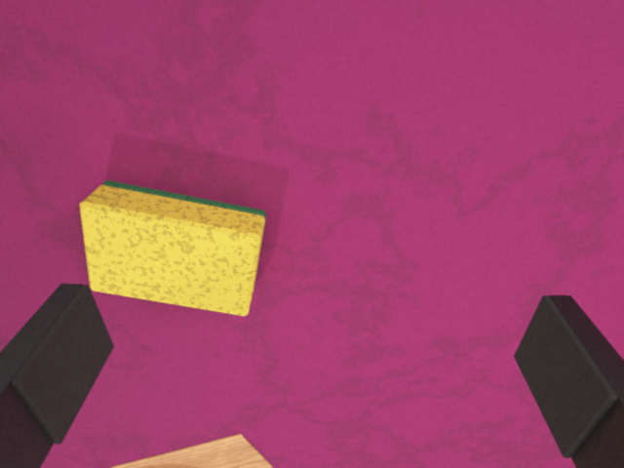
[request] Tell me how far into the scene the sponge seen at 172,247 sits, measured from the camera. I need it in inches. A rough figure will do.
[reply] About 9 in.
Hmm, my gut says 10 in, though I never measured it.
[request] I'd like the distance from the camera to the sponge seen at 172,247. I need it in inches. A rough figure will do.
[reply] About 9 in.
